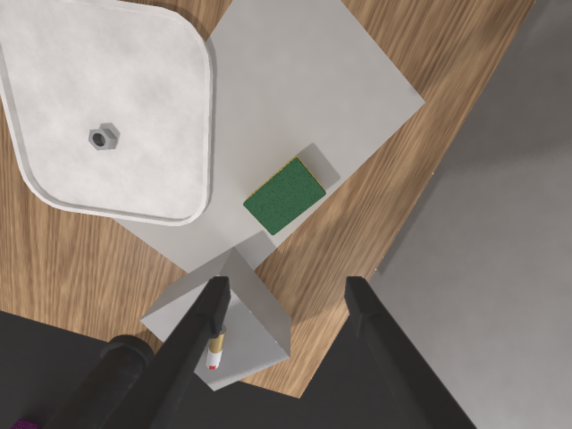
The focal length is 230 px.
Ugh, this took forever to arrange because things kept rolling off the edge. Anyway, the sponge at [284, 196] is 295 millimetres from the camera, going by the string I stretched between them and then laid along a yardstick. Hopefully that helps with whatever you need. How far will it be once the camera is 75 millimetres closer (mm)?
220
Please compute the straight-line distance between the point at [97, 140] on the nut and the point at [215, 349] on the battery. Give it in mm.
316
